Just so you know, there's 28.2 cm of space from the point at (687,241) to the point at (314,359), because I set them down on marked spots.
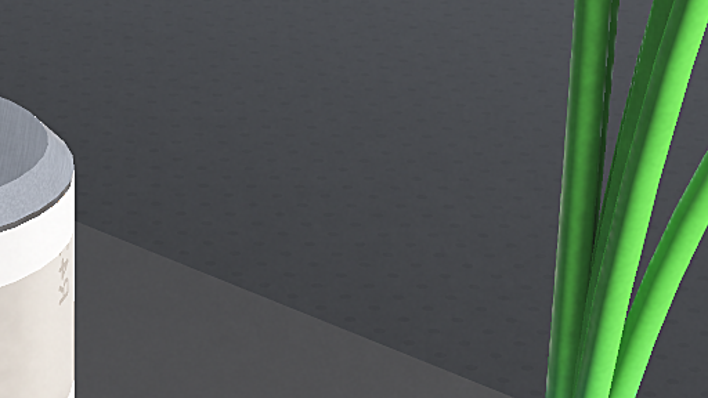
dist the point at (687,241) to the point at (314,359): 28.2 cm
